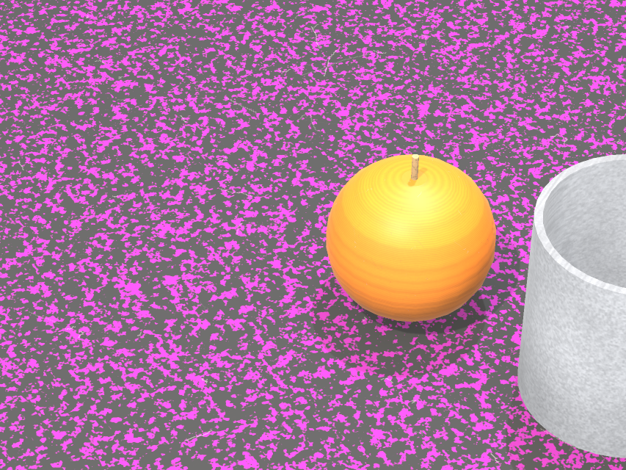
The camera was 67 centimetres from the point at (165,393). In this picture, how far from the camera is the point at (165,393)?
67 centimetres.

